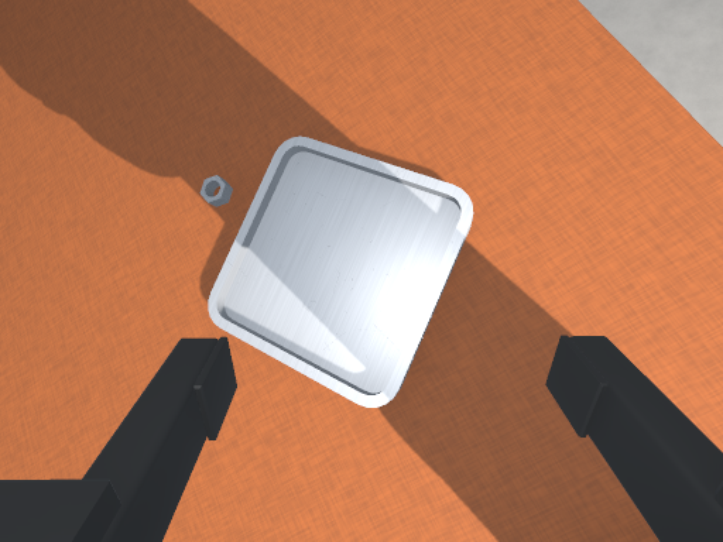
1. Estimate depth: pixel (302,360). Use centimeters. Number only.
19.1
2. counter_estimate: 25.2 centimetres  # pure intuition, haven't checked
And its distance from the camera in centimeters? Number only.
19.1
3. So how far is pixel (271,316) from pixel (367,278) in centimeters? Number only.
6
